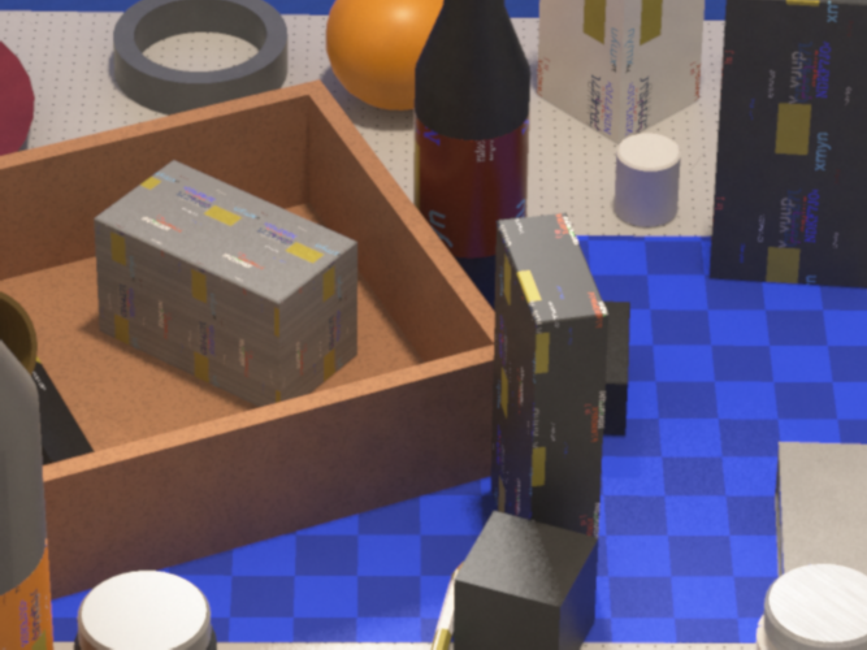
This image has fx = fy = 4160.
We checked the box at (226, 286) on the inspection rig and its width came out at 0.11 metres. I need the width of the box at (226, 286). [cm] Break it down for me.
True size: about 11.0 cm, as given
So the width is 11.0 cm.
